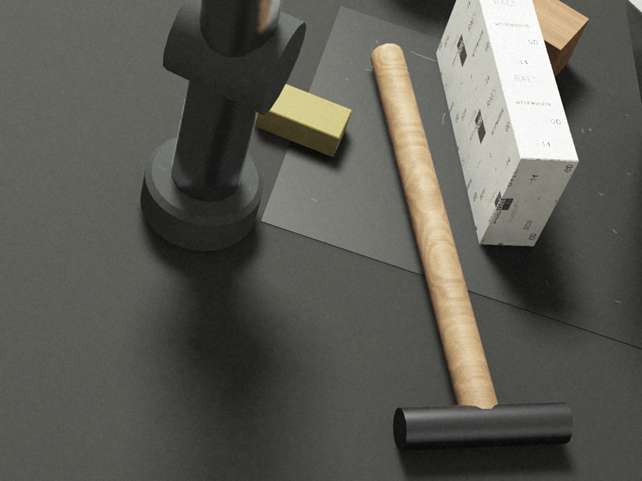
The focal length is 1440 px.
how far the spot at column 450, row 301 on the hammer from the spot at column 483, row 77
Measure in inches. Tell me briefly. Close to 6.8 in.
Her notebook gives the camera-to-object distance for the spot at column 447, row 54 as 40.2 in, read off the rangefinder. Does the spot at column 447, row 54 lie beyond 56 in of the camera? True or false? false
